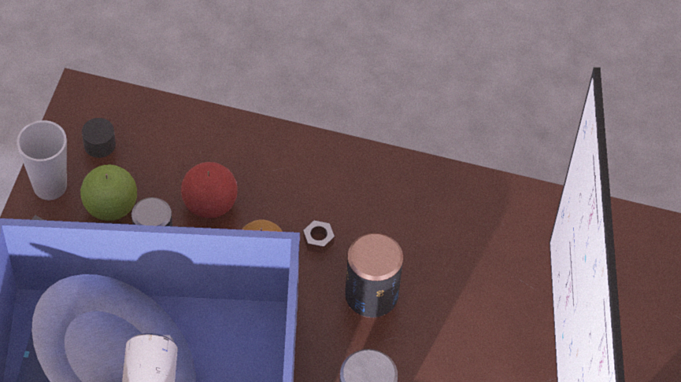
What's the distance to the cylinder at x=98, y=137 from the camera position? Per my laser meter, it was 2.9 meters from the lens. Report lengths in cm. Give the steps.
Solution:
Distance = 290.0 cm (your figure)
No estimate is needed, so the answer is 290.0 cm.
